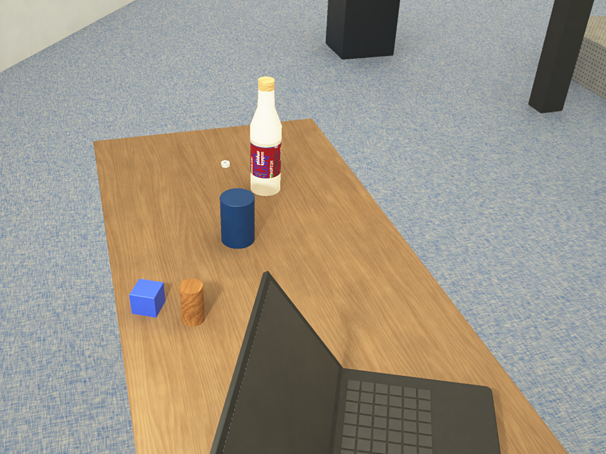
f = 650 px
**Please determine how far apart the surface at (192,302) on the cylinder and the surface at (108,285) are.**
128.6 cm

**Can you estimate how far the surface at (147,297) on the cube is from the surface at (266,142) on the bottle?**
40.2 cm

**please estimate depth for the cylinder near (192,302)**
95.6 cm

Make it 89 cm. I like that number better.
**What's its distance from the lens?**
95.6 cm

